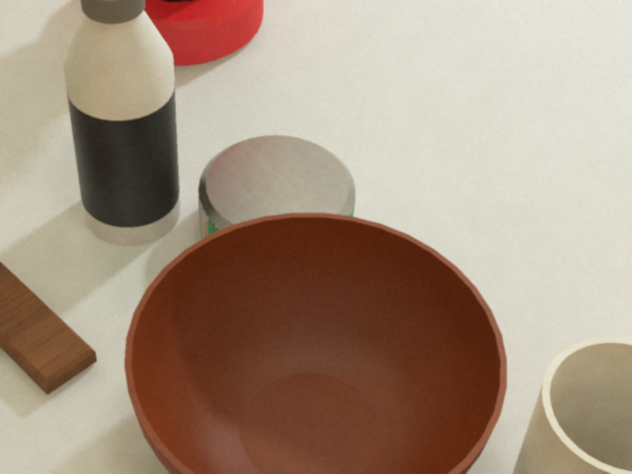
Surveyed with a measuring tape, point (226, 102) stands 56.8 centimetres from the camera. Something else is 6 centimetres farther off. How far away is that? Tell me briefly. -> That comes to 62.8 centimetres.
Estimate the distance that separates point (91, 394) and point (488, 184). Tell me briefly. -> I get 20.9 centimetres.
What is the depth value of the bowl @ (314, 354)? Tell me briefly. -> Depth: 46 centimetres.
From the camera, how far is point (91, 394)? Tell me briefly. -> That's 44.7 centimetres.
